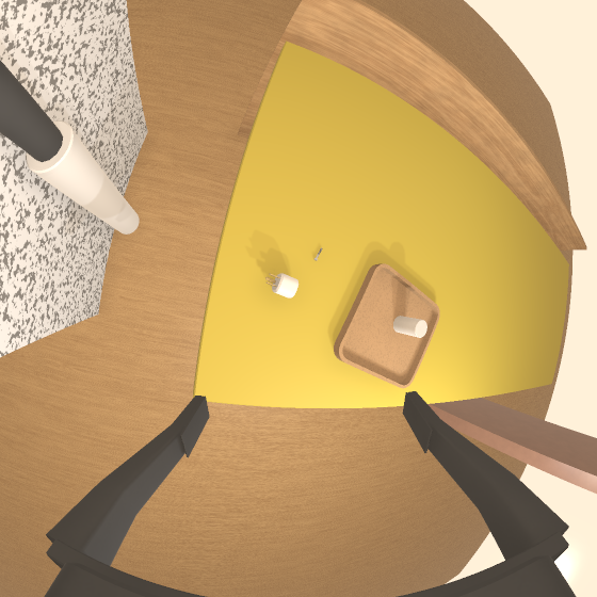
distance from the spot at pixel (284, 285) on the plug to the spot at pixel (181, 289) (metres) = 0.663
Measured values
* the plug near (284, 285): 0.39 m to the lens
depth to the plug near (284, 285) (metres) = 0.39
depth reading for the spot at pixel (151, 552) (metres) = 0.885
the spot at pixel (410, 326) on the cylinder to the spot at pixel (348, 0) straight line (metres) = 0.659
